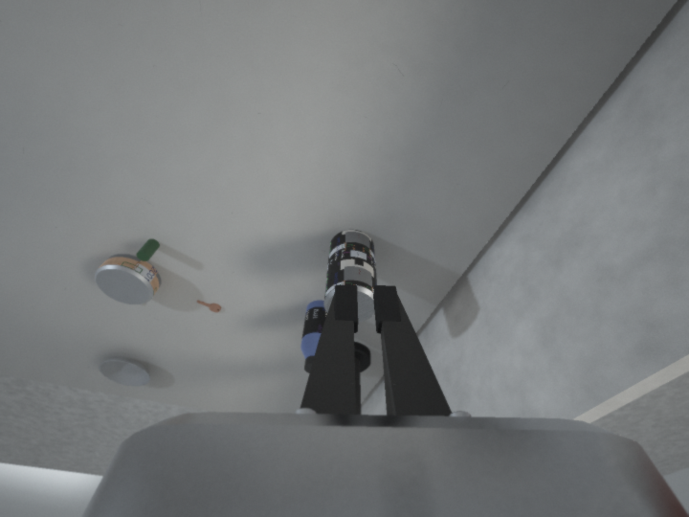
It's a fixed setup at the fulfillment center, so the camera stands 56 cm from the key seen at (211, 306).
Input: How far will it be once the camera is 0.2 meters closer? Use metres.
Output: 0.36 meters
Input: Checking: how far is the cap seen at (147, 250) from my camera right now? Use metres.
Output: 0.456 meters
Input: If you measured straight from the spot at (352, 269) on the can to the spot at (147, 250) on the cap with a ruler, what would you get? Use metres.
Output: 0.301 meters
